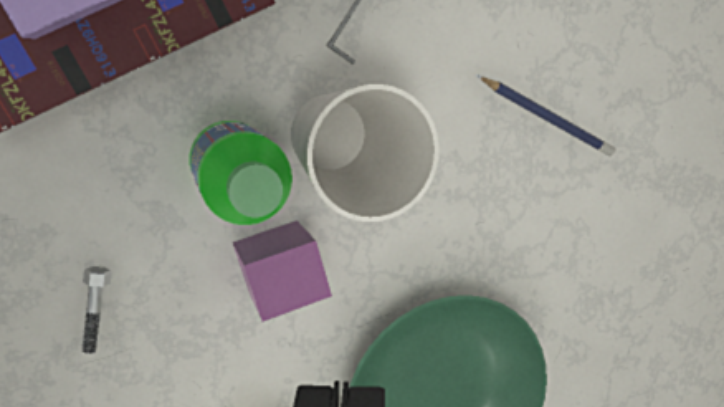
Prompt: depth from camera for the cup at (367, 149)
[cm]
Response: 52.5

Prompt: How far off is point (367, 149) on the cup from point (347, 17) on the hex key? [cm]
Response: 9.7

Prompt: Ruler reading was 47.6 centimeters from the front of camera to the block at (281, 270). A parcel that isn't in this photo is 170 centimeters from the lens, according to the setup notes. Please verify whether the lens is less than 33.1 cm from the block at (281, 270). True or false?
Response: false

